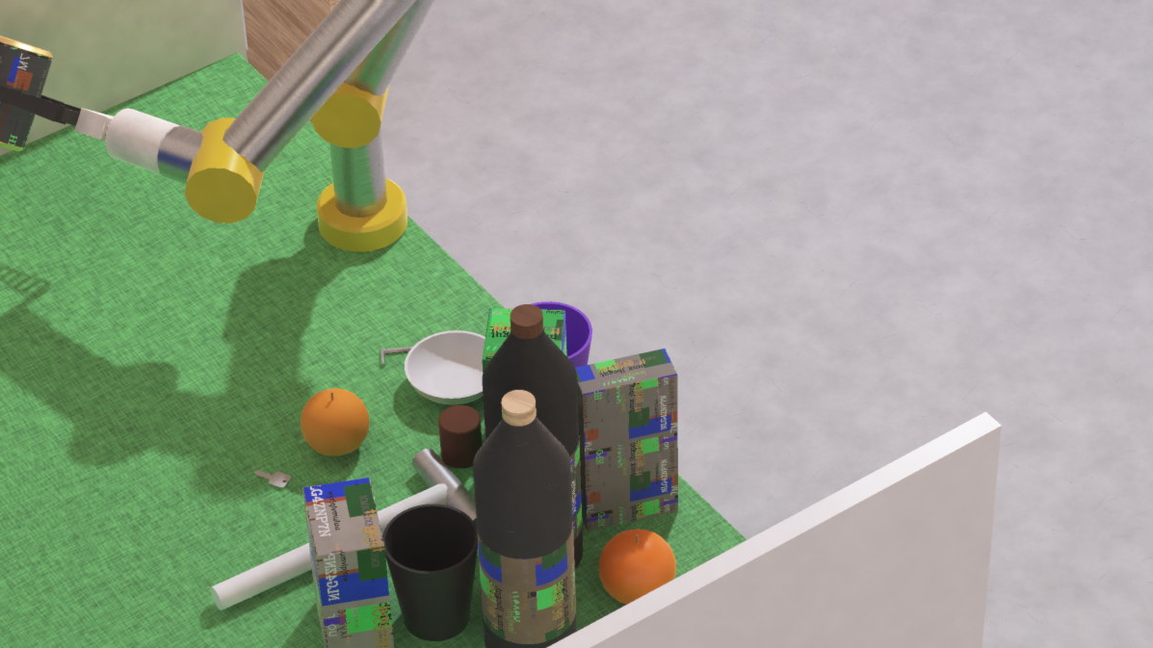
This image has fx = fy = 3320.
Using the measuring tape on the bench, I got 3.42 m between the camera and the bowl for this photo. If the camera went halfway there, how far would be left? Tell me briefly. That comes to 1.71 m.
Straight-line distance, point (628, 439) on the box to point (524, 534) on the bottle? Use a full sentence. Taking depth into account, point (628, 439) on the box and point (524, 534) on the bottle are 0.23 m apart.
